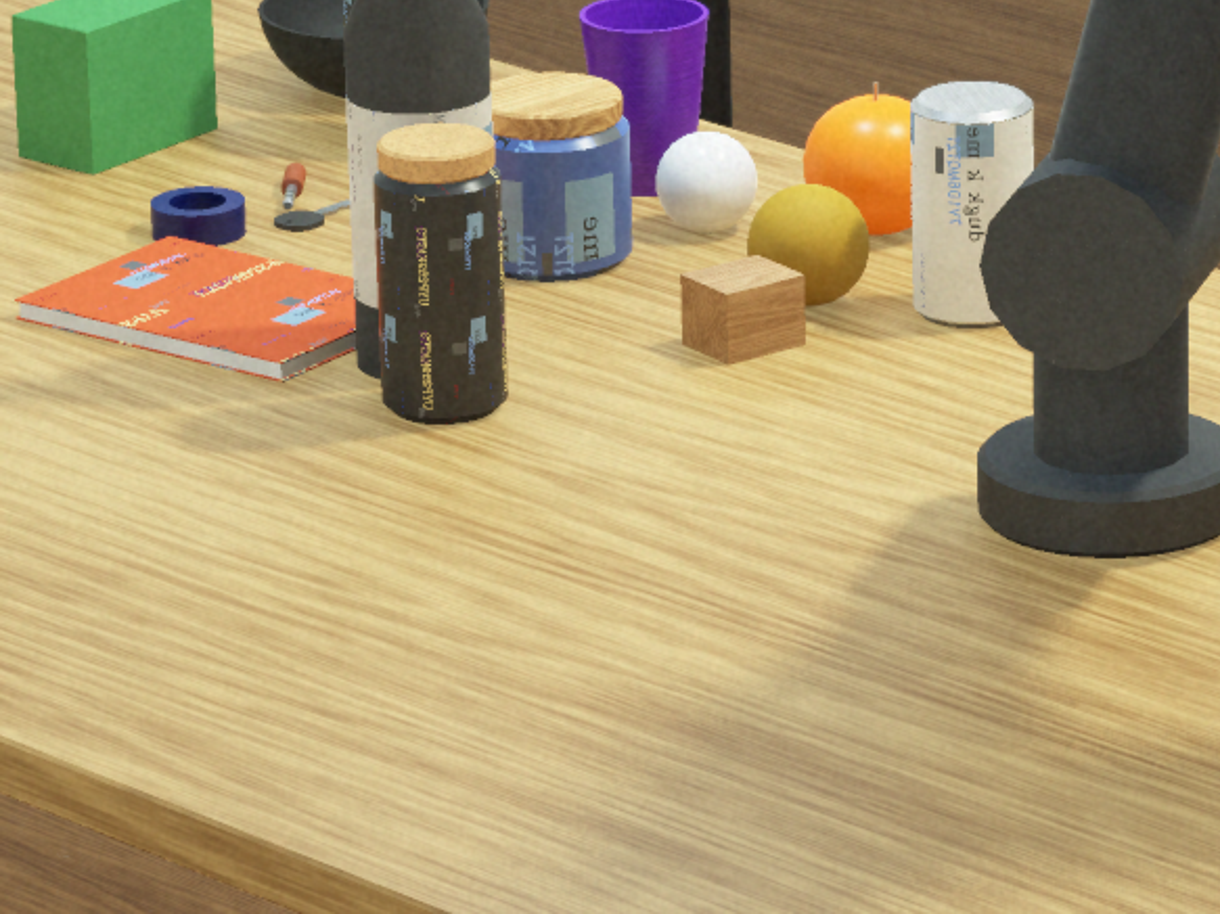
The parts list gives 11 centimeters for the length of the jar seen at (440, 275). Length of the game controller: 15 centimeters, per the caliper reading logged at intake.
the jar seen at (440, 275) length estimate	11 centimeters.
